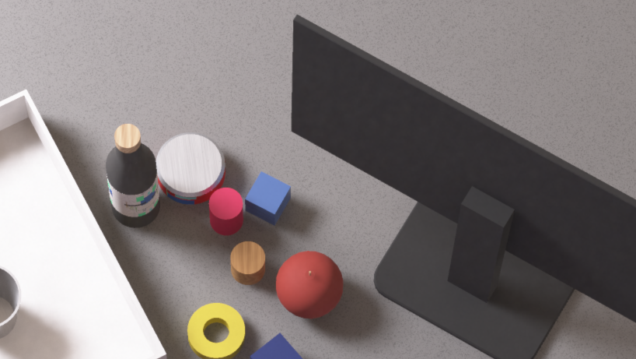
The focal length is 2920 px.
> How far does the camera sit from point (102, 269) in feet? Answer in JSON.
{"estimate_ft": 11.7}
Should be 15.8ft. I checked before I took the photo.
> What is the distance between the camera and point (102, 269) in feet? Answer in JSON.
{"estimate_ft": 15.8}
